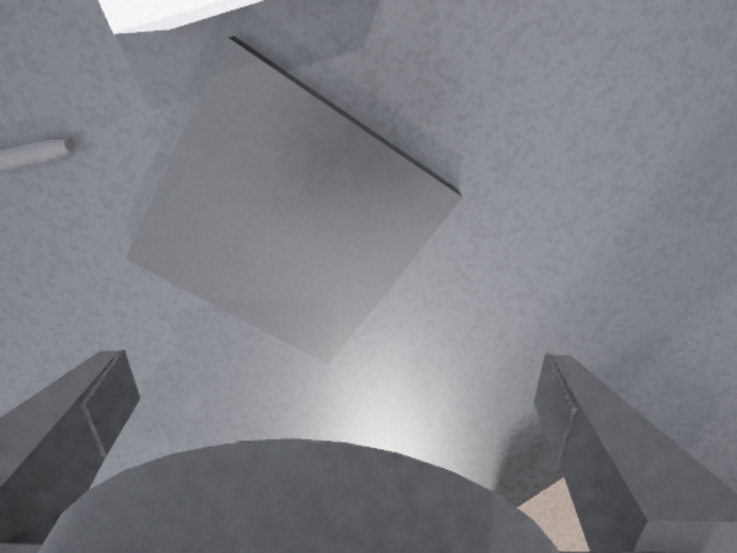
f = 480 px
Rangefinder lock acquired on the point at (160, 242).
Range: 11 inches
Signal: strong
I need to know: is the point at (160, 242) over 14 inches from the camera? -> No
